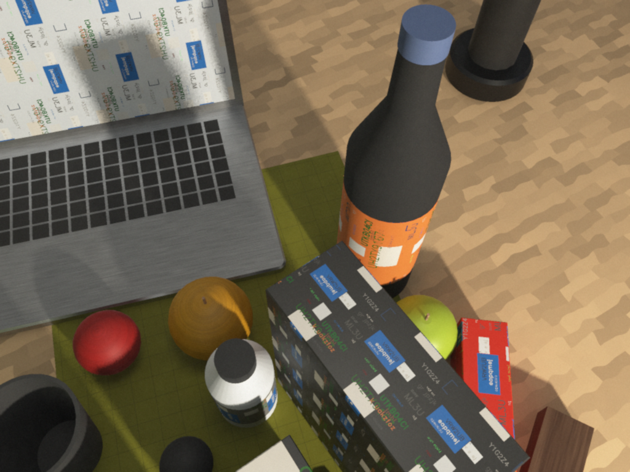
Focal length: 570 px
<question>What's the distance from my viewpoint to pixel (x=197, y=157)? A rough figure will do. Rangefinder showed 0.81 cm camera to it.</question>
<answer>I think there's been a mix-up: it looks like 63 cm, not 0.81 cm.</answer>
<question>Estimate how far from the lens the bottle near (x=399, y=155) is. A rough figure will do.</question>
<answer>The depth is 38 cm.</answer>
